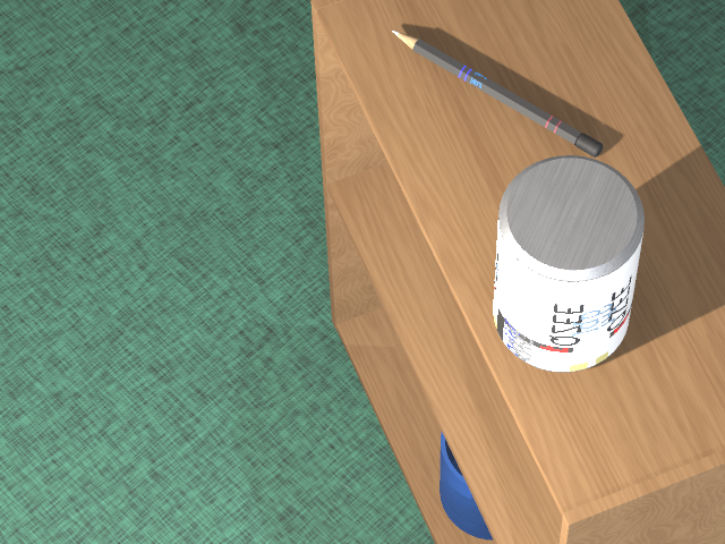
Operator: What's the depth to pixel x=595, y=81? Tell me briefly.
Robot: Close to 4.6 feet.
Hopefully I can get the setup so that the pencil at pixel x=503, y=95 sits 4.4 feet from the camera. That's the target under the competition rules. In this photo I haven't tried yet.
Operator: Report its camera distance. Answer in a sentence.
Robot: It's roughly 4.6 feet from the lens.
